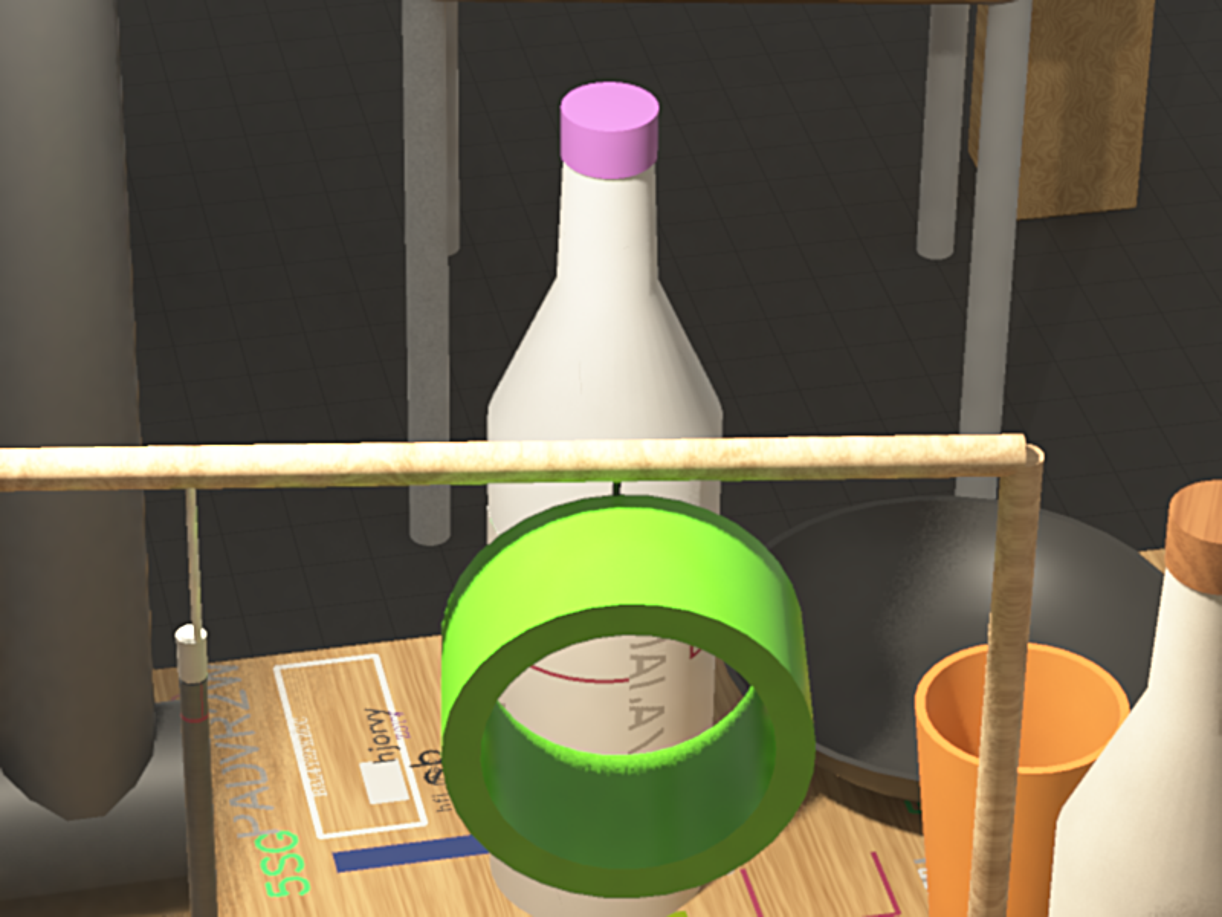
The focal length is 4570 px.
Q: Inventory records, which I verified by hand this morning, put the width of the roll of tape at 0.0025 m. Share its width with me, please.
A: 0.0025 m can't be right. It looks like about 0.09 m.
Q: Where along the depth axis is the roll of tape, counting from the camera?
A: About 1.22 m
